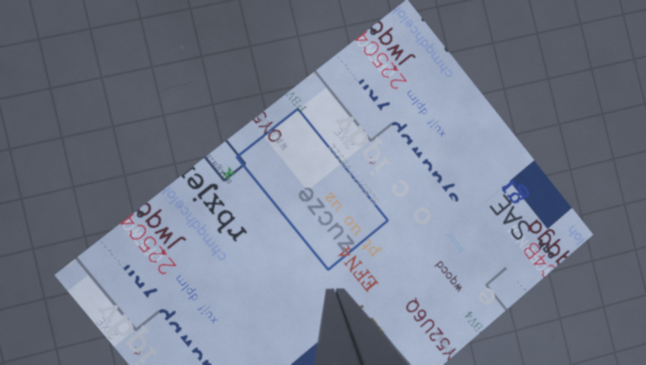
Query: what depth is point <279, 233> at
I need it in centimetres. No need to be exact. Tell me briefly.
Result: The distance between the lens and point <279, 233> is 24 cm.
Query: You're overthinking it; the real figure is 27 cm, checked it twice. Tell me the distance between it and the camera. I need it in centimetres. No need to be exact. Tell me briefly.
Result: The distance between the lens and point <279, 233> is 27 cm.
